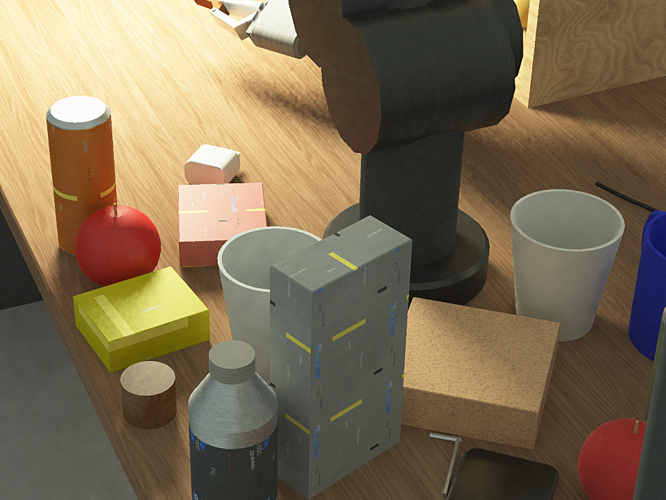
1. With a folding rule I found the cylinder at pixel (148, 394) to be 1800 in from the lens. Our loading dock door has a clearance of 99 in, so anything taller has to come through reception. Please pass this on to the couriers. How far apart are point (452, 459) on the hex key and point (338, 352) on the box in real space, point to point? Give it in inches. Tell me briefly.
I get 5.7 in.
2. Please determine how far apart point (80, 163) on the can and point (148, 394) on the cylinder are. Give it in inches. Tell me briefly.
Just about 9.4 in.
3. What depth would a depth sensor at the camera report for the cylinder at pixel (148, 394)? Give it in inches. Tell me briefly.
Roughly 43 in. The 1800 in figure must have the wrong number or unit.
